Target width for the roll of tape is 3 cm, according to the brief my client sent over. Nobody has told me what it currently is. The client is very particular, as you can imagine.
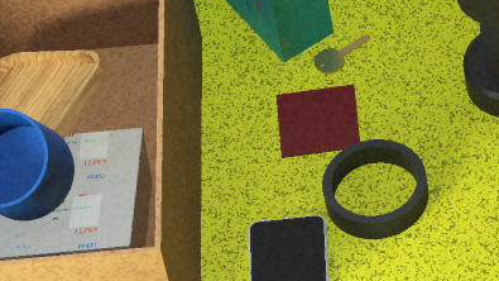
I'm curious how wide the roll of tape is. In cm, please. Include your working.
Depth ≈ 290.2 cm
Opposite edges: (322, 189), (427, 189)
Span in pixels = 427 - 322 = 105 px
Focal length ≈ 3290 px
Actual span = depth × span in pixels / focal length = 290.2 × 105 / 3290 = 9.3 cm
